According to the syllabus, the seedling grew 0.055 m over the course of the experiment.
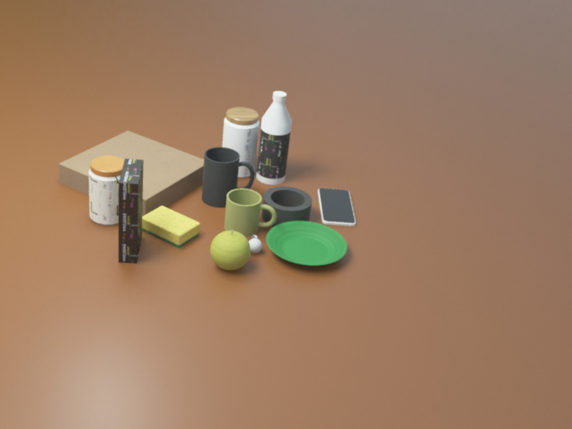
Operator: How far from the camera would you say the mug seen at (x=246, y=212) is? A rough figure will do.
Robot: Maybe 1.7 m.
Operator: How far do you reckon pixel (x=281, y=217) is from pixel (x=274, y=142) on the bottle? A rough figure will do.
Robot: Straight line: 0.2 m.
